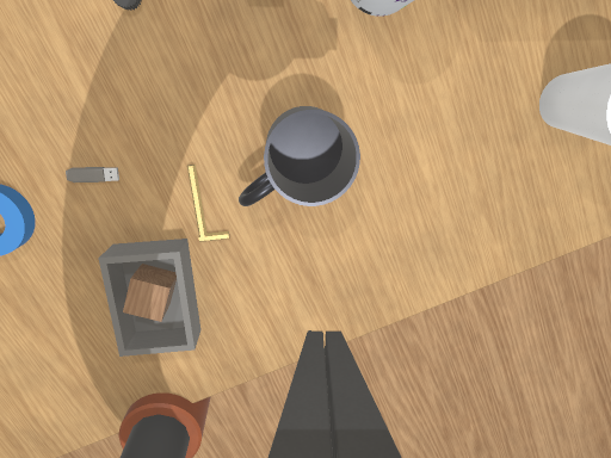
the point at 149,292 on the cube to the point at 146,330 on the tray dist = 7.4 cm.
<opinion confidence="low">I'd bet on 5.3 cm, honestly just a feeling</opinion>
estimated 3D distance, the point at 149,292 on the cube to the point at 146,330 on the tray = 7.4 cm.
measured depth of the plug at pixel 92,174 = 40.9 cm.
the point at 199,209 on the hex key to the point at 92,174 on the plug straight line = 10.2 cm.
